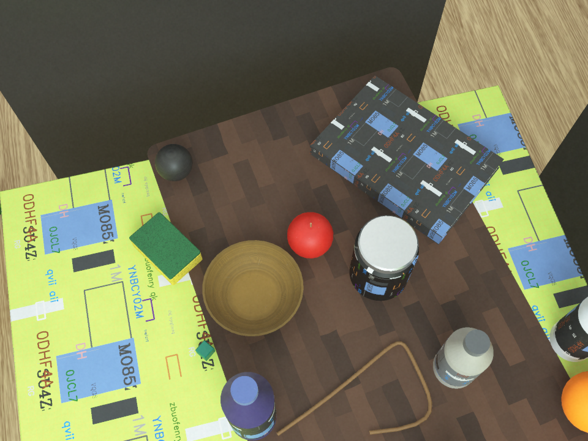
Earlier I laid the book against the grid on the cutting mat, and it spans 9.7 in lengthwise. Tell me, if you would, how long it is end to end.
9.7 in.

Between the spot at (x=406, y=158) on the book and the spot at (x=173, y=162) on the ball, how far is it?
About 13.8 in.

